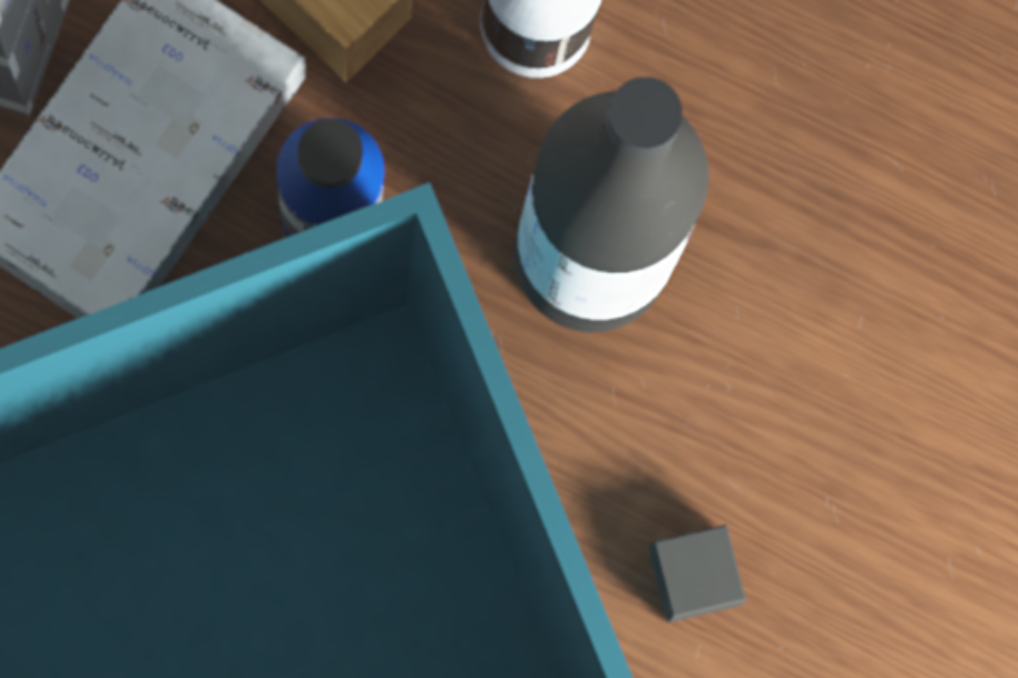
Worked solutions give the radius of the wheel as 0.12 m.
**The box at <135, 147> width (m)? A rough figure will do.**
0.1

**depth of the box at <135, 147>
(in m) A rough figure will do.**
1.6

